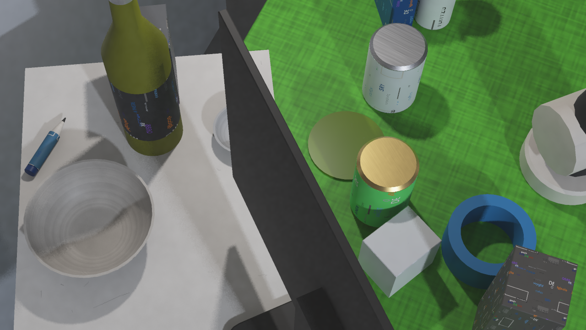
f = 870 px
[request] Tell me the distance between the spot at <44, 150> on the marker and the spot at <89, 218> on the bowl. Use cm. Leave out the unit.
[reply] 11.2
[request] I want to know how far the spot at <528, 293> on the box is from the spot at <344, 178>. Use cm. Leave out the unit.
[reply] 32.6
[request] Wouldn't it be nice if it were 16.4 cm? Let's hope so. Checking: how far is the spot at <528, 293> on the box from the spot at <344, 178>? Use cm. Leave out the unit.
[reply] 32.6
